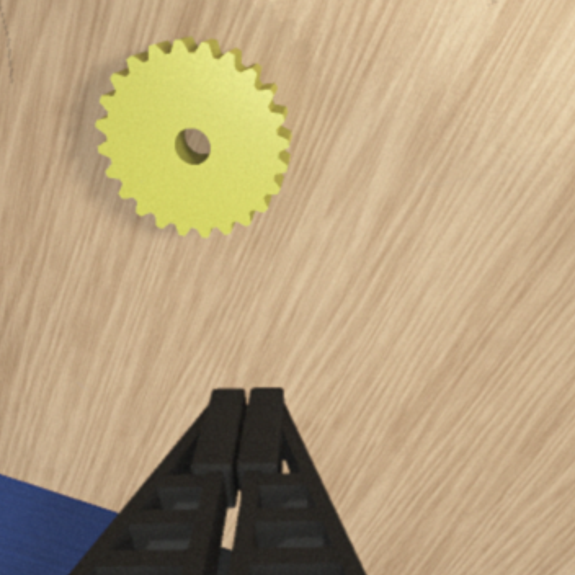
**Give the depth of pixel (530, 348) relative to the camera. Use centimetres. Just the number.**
20.9

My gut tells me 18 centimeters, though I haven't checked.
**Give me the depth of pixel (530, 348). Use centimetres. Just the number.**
20.9

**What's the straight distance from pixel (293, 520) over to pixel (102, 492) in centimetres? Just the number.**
19.7

